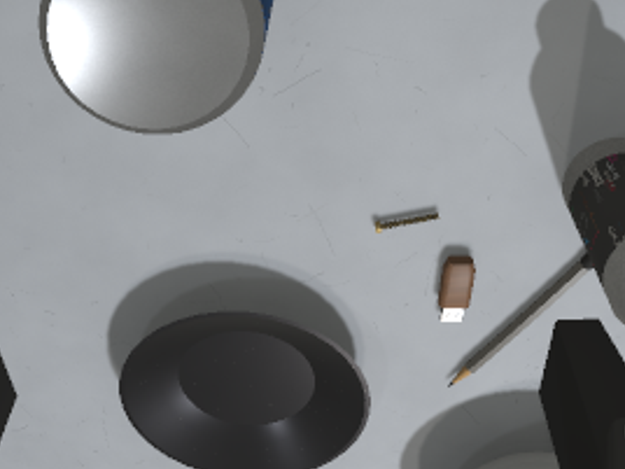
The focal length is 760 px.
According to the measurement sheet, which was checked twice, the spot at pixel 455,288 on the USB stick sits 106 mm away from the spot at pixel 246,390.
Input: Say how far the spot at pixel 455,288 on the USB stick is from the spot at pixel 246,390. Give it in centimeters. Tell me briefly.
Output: Straight line: 10.6 cm.
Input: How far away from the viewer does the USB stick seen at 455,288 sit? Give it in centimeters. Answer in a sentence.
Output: The depth is 28.8 cm.
